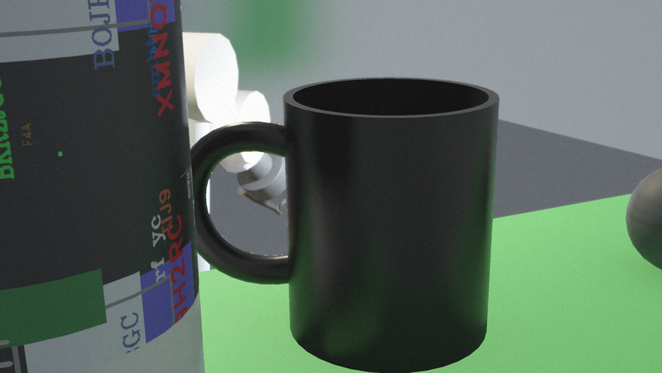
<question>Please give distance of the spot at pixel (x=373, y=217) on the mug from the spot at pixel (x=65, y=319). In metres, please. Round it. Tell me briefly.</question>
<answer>The distance is about 0.09 metres.</answer>
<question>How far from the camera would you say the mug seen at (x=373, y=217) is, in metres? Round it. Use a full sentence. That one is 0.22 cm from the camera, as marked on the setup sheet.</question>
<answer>Roughly 0.22 metres. The 0.22 cm figure must have the wrong number or unit.</answer>
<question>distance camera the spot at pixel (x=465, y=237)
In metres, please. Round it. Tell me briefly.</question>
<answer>The spot at pixel (x=465, y=237) sits about 0.23 metres away.</answer>
